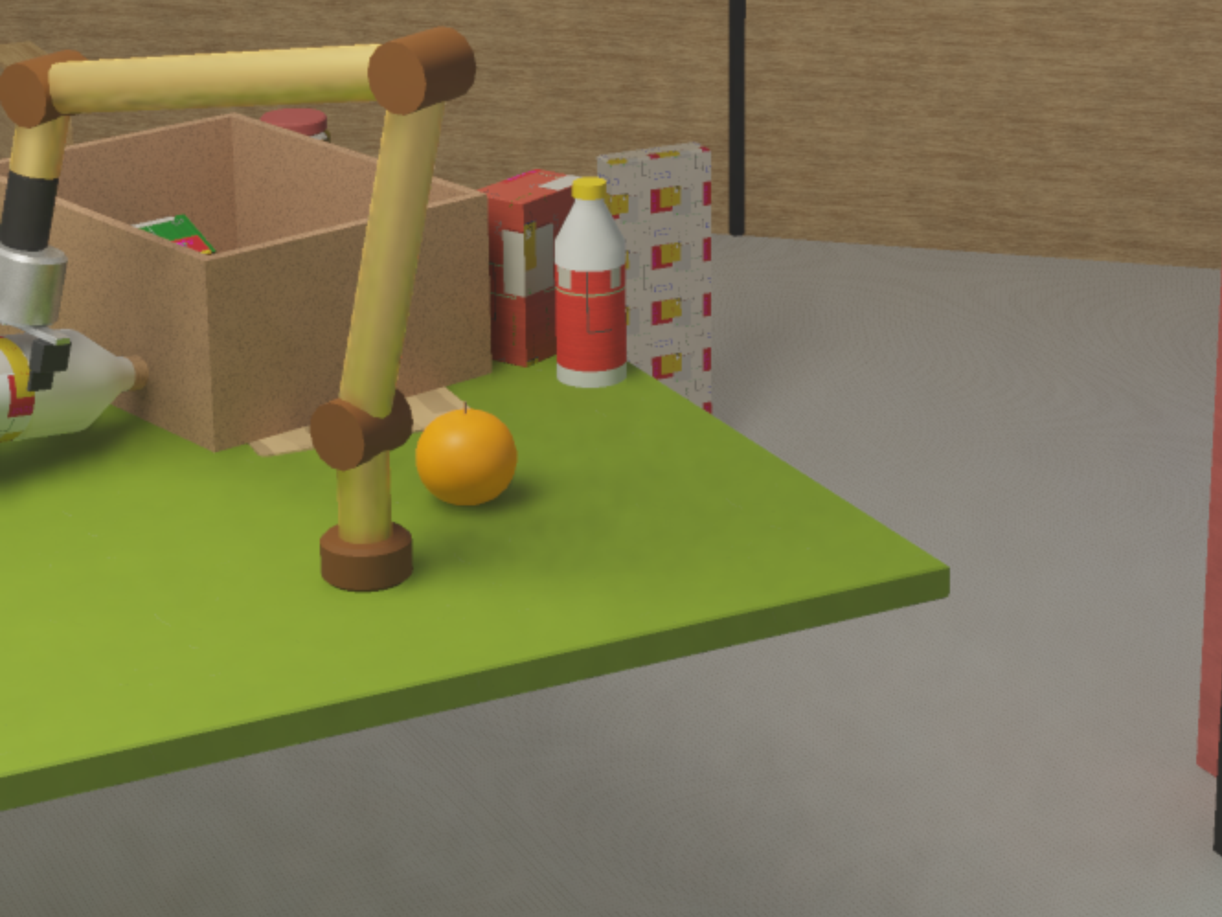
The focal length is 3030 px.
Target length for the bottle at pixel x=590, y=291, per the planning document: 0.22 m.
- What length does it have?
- 0.19 m
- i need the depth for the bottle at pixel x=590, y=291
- 2.71 m
